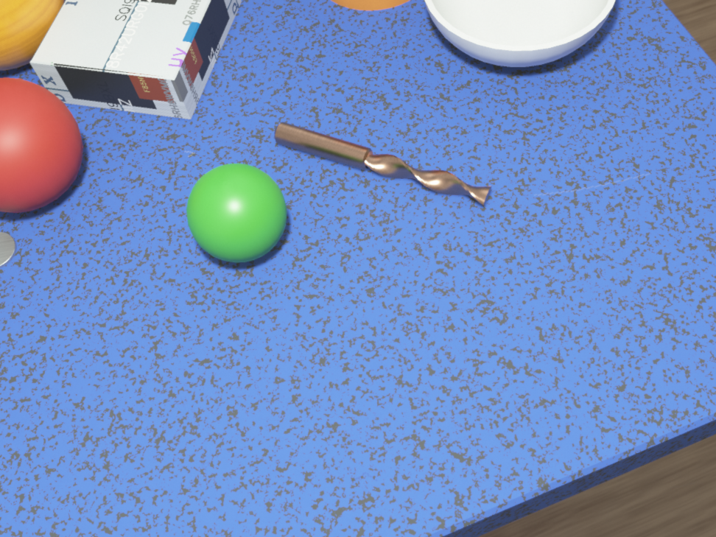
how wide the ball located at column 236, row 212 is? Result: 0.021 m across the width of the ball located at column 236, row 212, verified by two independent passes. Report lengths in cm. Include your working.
True span = 2.1 cm (your figure)
Answer: 2.1 cm
